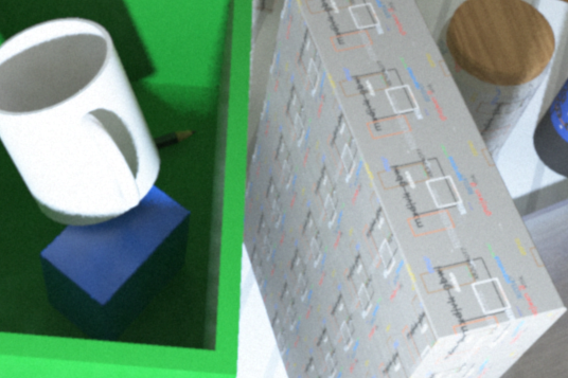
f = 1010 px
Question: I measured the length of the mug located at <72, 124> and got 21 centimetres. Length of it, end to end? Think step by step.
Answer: Actual size ≈ 21.0 cm (from the question)
No estimate is needed, so the answer is 21.0 cm.
